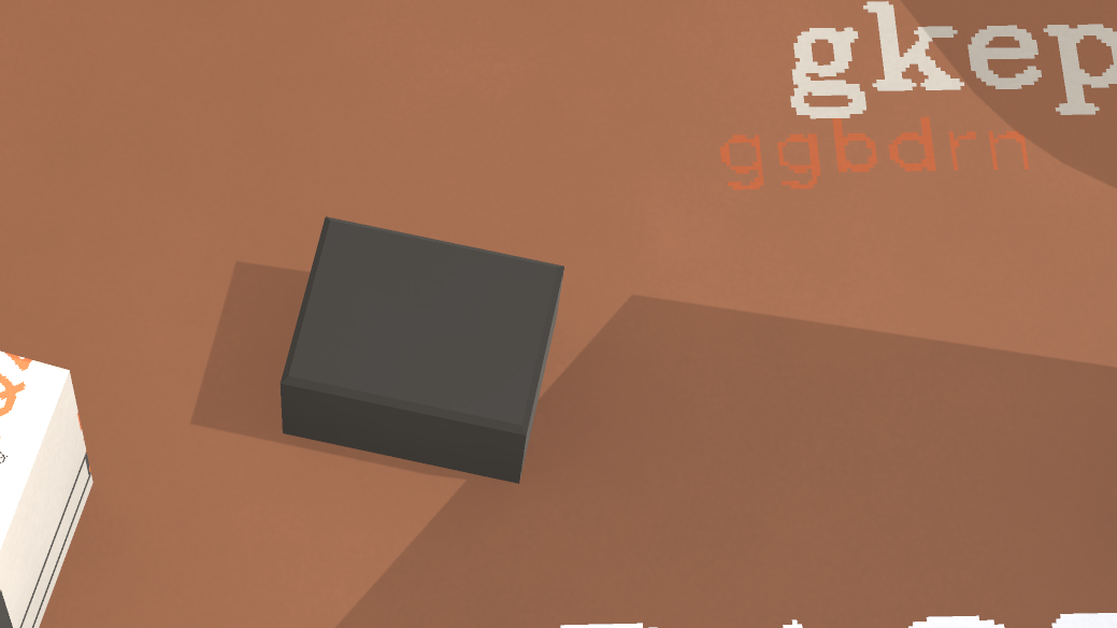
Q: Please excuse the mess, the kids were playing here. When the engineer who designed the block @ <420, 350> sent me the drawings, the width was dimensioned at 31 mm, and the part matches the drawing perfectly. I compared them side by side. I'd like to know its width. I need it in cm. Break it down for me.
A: Physical size = 3.1 cm, as given
There's nothing to calculate: the width is 3.1 cm.
